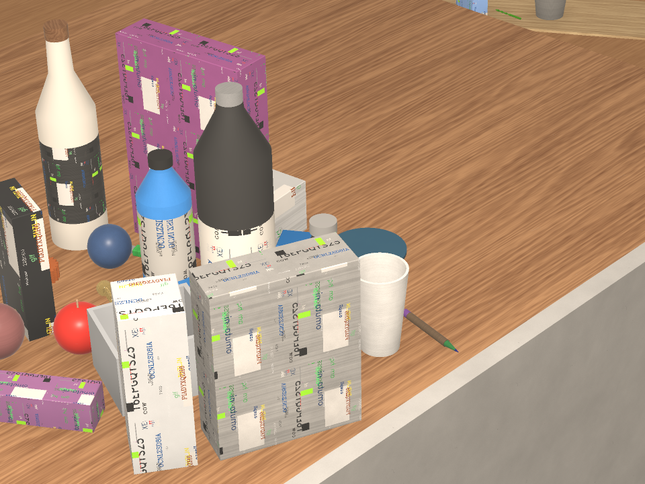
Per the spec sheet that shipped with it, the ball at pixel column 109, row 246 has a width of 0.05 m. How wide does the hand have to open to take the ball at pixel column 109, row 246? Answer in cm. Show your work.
Physical size ≈ 5.0 cm, as given
Answer: 5.0 cm
